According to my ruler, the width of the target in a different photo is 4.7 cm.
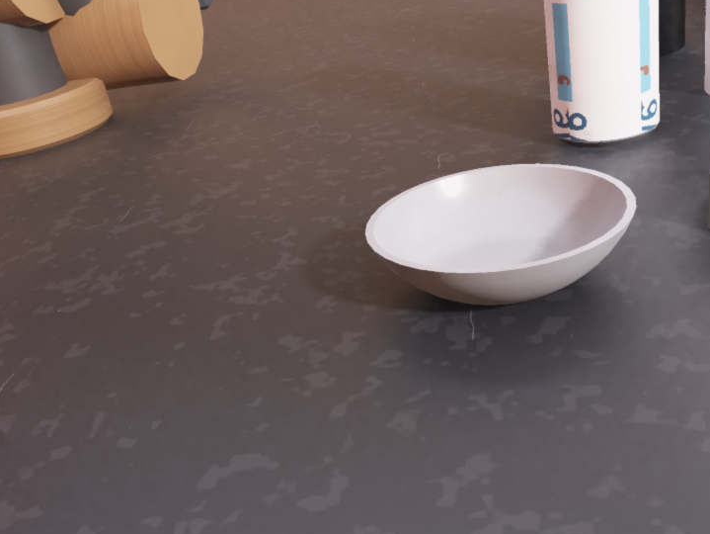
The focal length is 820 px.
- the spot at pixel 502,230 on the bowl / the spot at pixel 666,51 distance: 29 cm.
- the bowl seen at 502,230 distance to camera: 33.7 cm.
